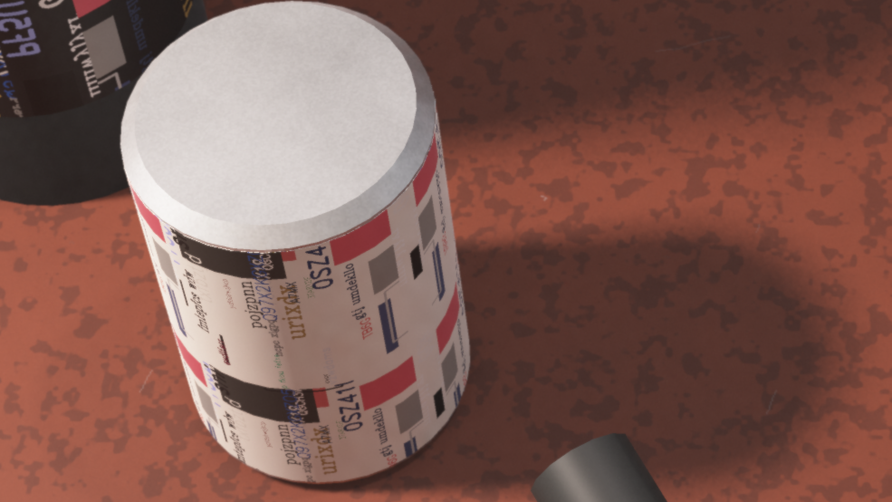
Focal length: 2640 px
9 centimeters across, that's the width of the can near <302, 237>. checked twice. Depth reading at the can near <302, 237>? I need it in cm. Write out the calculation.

True size = 9.0 cm (from the question)
Edges: (153, 267), (451, 218)
Size in pixels = √((451 − 153)² + (267 − 218)²) = 302 px
Distance from the camera = focal length × true size ÷ size in pixels = 2640 × 9.0 ÷ 302 = 78.7 cm
